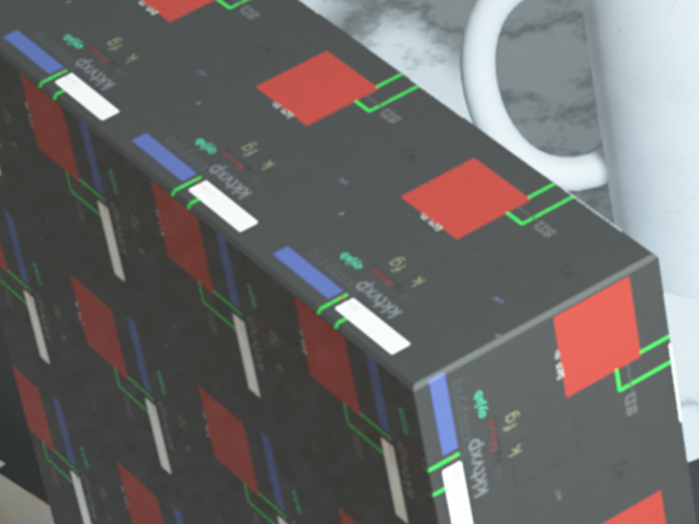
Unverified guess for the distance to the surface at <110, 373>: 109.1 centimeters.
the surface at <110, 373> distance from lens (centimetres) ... 87.4
